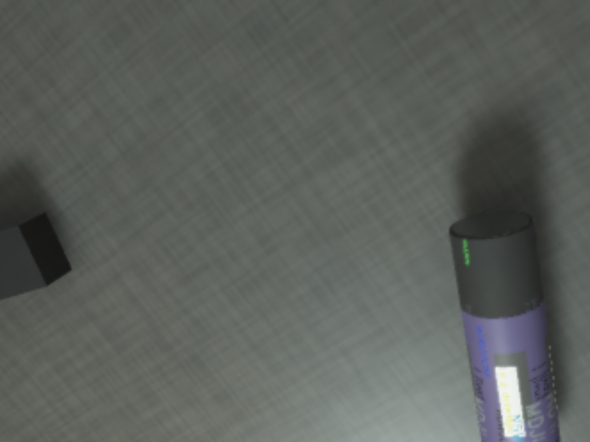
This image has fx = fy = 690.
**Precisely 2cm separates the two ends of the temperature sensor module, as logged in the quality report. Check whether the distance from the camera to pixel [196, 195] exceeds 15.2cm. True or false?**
true

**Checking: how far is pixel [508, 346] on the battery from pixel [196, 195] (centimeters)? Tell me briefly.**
The straight-line distance between pixel [508, 346] on the battery and pixel [196, 195] is 9.4cm.

